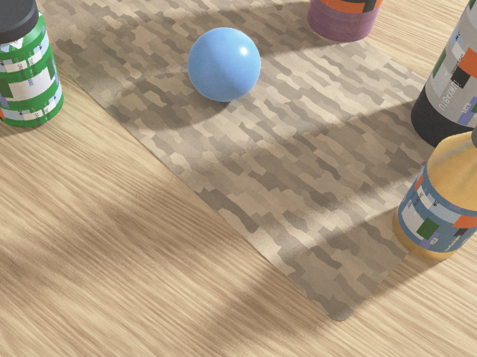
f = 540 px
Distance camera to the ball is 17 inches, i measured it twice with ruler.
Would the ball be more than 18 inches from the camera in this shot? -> Nope.
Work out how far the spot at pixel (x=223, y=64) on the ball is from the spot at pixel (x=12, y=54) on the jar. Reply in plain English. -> 6 inches
